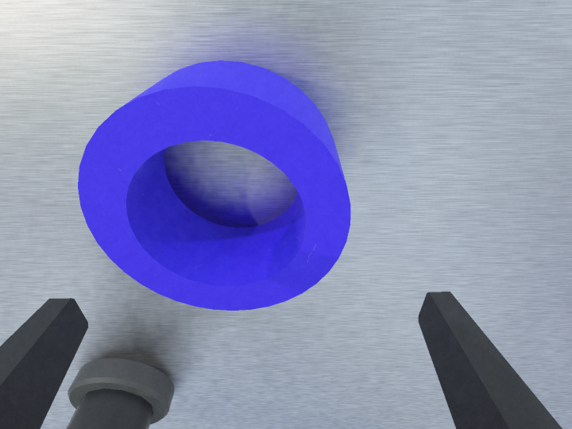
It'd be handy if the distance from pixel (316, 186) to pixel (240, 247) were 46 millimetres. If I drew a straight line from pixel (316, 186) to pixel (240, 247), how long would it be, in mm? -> 75 millimetres
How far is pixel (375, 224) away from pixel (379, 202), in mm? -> 16 millimetres
